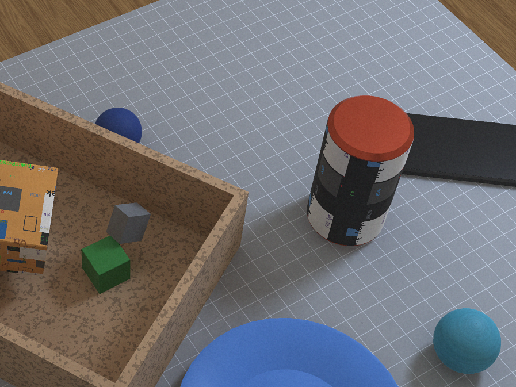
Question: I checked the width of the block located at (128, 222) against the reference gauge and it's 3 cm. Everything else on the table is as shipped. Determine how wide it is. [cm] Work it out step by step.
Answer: Real size = 3.0 cm (given)
Answer: 3.0 cm
